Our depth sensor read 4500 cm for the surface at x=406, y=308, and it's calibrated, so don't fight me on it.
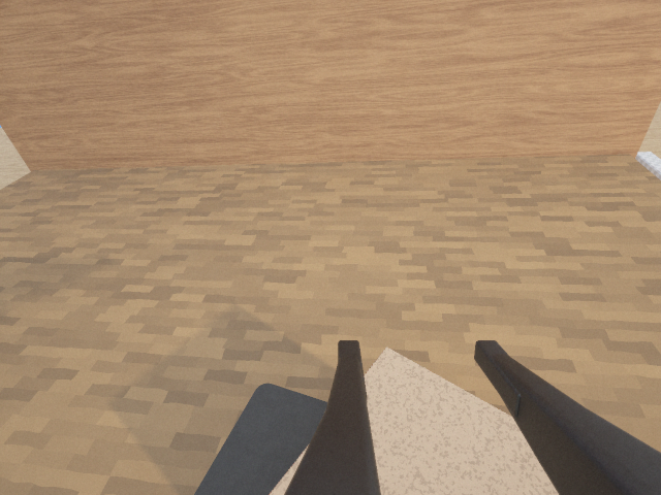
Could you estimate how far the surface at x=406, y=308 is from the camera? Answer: I think there's been a mix-up: it looks like 40.4 cm, not 4500 cm.
